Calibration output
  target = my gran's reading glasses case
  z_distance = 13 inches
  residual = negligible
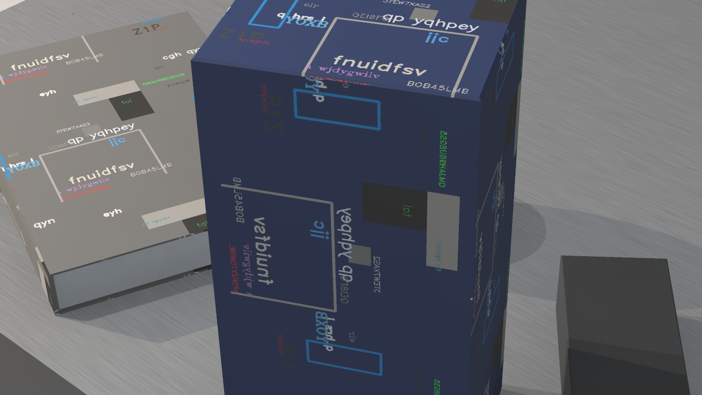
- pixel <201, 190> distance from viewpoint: 24.2 inches
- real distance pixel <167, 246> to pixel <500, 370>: 6.1 inches
